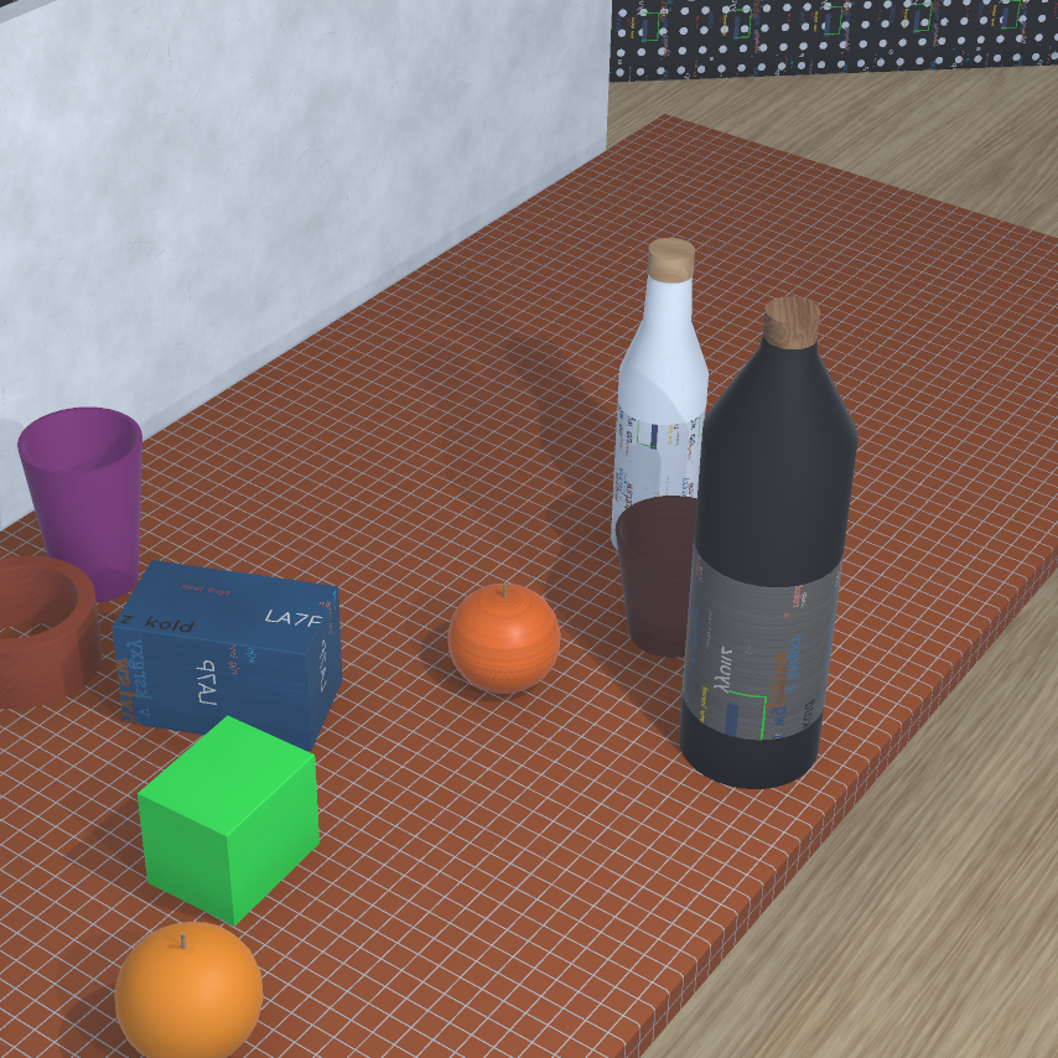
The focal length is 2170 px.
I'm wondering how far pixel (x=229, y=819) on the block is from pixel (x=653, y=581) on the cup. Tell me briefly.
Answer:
Looks like 33.1 cm.
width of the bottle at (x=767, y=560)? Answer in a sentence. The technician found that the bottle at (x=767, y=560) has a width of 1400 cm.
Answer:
1400 cm can't be right. It looks like about 8.5 cm.
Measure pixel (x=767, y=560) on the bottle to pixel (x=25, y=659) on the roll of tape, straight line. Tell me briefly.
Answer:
About 46.8 cm, straight-line.
